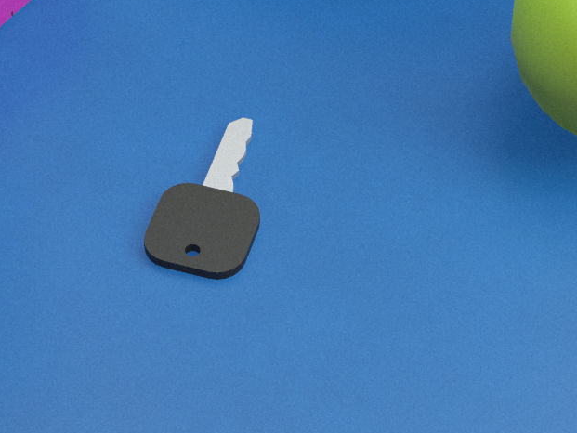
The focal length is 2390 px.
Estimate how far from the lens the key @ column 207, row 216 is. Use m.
0.612 m
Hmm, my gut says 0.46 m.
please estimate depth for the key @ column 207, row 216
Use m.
0.612 m
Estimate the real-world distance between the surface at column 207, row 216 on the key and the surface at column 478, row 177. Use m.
0.072 m
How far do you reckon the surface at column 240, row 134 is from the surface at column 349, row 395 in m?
0.087 m
